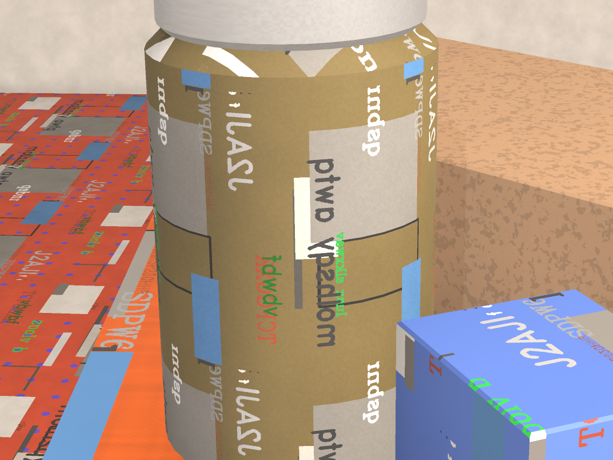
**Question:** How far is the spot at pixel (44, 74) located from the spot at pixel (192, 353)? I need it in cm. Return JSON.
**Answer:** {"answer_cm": 314.1}

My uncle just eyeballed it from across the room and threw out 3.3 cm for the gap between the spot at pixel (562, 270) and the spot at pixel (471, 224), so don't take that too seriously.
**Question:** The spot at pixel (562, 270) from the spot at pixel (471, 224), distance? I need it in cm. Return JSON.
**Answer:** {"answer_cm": 3.4}

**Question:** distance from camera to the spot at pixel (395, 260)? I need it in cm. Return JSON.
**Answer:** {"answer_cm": 34.1}

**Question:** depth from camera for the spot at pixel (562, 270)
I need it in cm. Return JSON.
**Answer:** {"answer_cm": 40}

